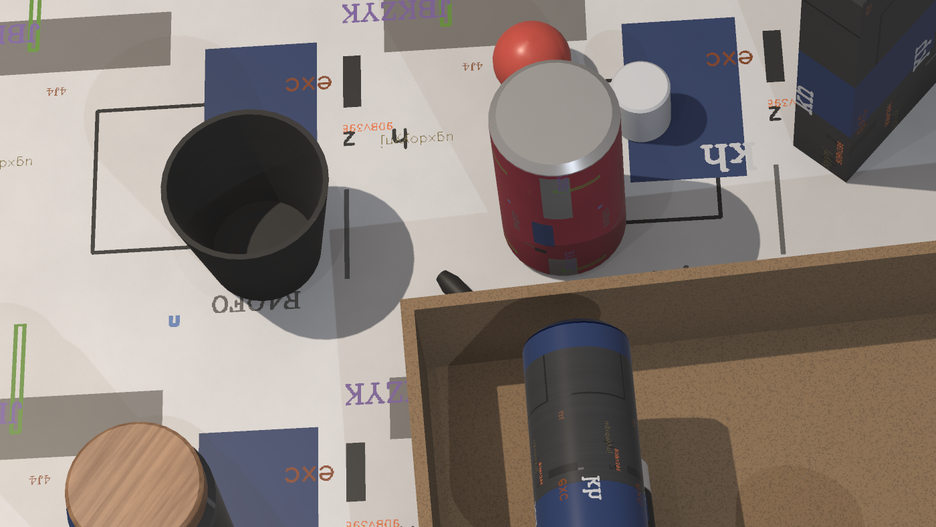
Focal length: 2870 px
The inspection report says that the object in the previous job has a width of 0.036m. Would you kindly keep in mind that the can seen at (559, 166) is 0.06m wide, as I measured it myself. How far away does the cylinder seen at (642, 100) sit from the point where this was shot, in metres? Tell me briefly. That's 1.41m.
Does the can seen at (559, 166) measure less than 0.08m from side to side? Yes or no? Yes.
